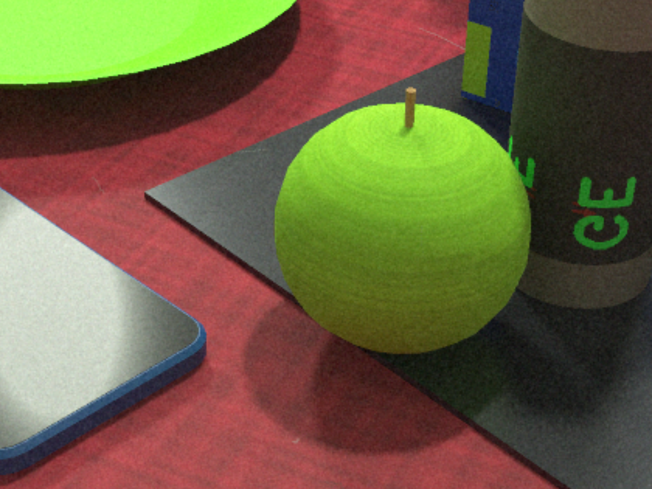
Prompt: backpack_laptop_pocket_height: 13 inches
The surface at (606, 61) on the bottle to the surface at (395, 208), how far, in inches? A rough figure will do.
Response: About 3 inches.

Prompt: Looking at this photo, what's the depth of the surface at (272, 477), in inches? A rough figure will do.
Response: About 14 inches.

